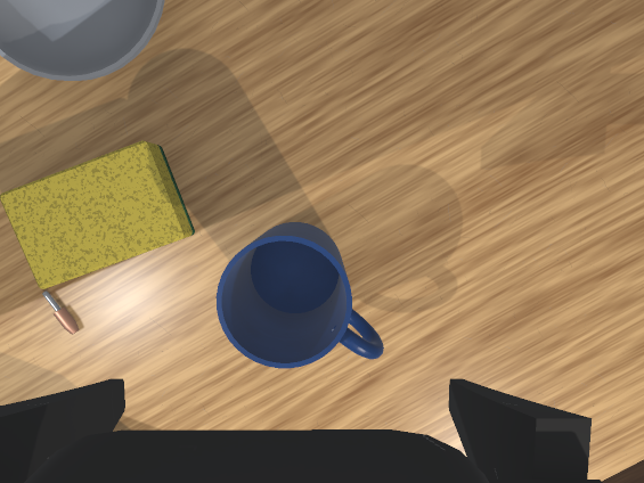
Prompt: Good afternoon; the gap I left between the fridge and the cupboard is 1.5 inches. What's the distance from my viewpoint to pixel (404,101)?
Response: roughly 13.1 inches

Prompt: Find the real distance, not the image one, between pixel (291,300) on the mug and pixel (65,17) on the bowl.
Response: roughly 10.3 inches

